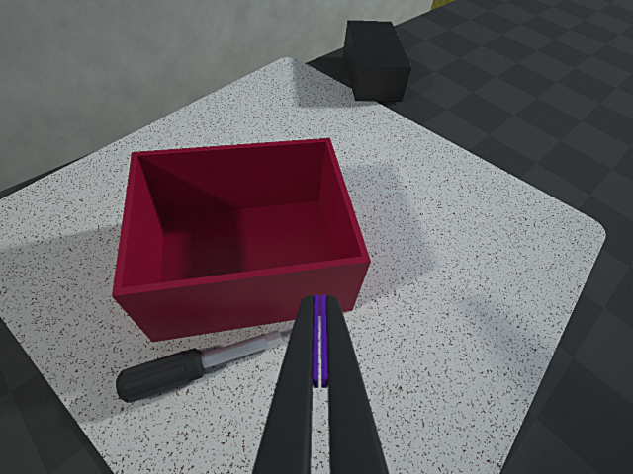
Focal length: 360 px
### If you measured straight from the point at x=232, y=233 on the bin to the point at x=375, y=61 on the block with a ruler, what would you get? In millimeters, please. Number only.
252

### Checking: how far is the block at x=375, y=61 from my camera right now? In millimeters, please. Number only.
395

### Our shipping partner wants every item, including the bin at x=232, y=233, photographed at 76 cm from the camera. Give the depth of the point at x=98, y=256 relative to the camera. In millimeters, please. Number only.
281

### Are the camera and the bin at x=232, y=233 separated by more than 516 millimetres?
no

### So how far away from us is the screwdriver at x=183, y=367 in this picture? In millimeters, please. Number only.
218

